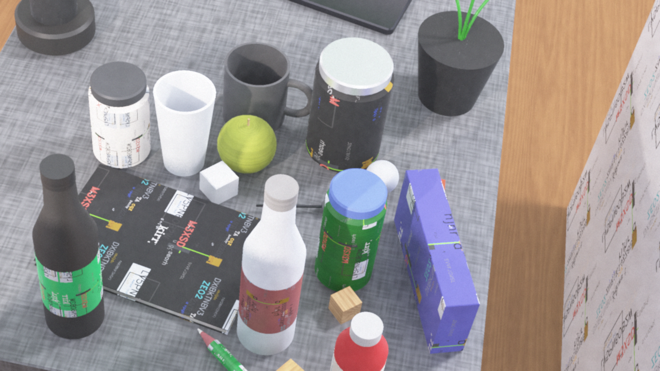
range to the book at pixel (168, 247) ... 1.184 m
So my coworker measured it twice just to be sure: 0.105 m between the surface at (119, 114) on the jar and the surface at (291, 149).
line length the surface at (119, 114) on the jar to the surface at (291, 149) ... 0.105 m
